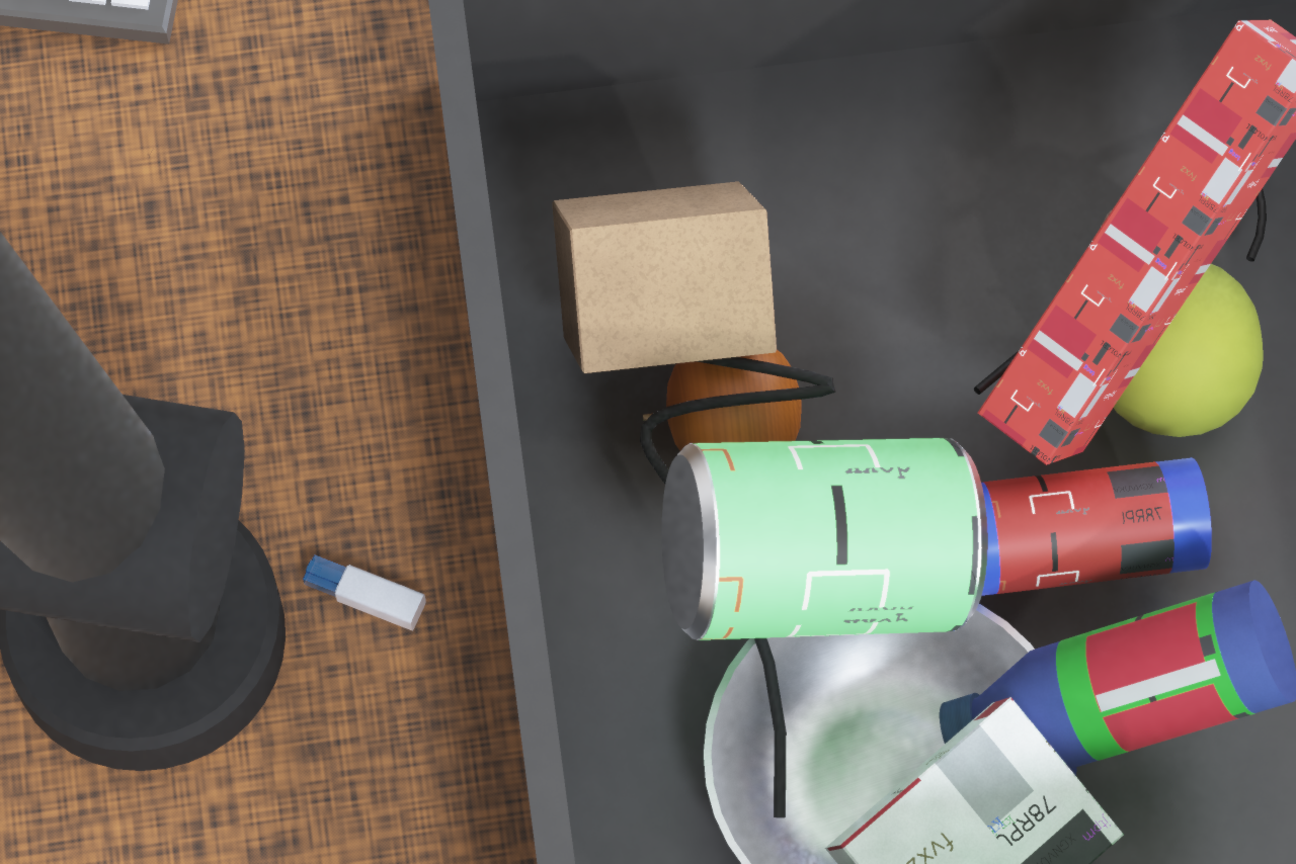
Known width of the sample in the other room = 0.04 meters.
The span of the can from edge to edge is 0.07 meters.
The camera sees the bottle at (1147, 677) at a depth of 1.4 meters.
